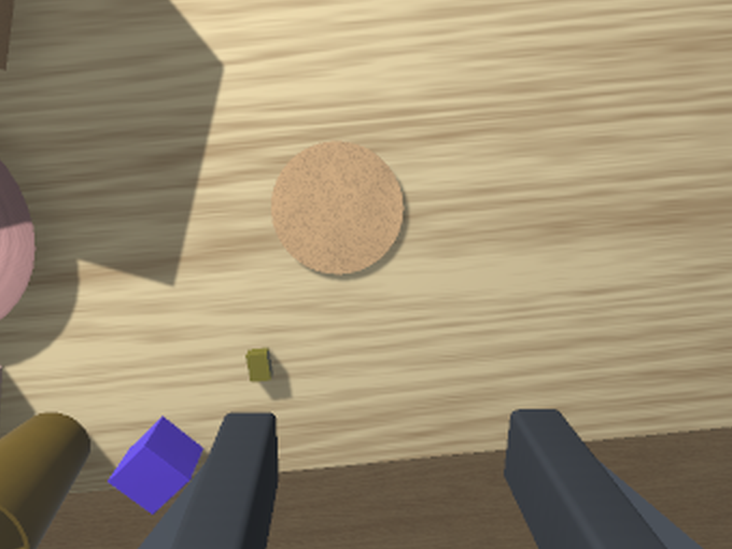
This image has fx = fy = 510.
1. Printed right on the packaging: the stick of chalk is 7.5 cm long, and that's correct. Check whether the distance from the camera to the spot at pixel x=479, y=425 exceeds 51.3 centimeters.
no
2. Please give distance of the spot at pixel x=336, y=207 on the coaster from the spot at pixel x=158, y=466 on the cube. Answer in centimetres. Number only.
24.2
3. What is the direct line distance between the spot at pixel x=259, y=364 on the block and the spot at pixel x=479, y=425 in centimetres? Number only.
19.9
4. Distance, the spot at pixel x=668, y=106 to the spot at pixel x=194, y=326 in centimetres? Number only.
39.9
